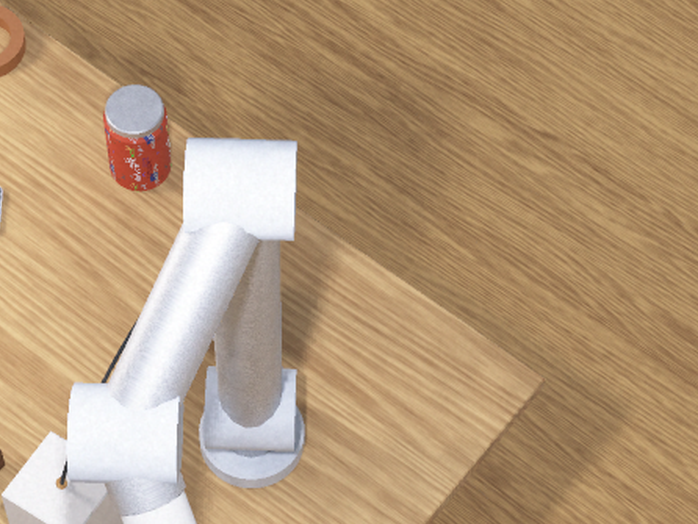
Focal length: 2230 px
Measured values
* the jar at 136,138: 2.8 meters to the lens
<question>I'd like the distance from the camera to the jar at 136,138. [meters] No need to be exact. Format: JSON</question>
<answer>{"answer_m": 2.8}</answer>
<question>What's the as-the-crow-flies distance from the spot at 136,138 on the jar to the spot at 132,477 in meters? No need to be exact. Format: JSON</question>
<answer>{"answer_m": 0.7}</answer>
